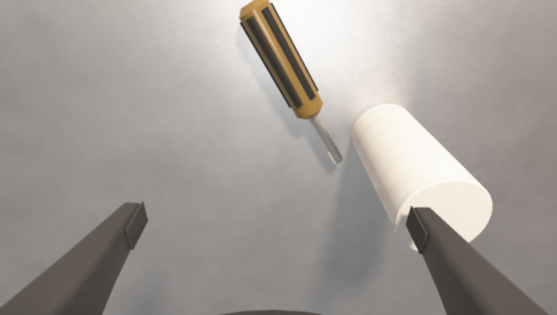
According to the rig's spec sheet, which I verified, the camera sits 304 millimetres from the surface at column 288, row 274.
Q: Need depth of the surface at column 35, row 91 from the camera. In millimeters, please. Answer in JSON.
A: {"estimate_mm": 216}
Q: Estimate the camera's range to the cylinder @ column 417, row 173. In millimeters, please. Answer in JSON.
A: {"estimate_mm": 151}
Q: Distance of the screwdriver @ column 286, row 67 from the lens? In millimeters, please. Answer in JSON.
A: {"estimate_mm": 191}
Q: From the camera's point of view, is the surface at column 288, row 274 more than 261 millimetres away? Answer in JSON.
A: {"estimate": true}
